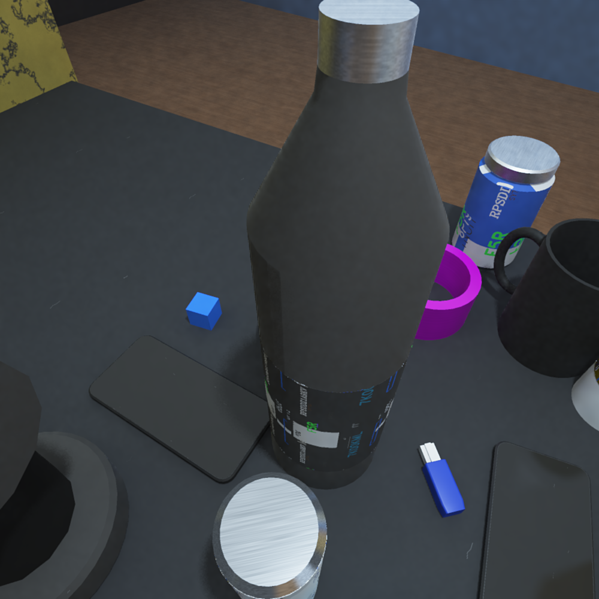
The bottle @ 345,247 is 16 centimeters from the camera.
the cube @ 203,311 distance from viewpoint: 43.7 centimeters
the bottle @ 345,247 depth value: 16 centimeters
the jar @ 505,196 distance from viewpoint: 43.3 centimeters
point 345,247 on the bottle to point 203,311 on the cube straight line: 30.1 centimeters
